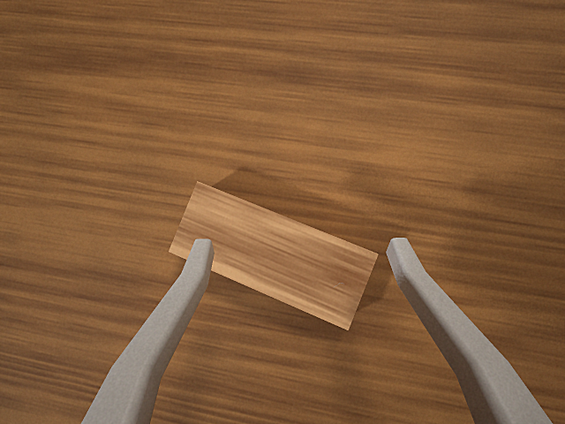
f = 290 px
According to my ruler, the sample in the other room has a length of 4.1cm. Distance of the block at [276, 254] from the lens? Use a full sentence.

Seen from the camera, the block at [276, 254] lies at a depth of 17.1cm.

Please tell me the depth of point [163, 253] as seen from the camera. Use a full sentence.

The range from the camera to point [163, 253] is 20.4cm.

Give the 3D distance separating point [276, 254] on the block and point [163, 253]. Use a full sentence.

The distance from point [276, 254] on the block to point [163, 253] is 8.6cm.

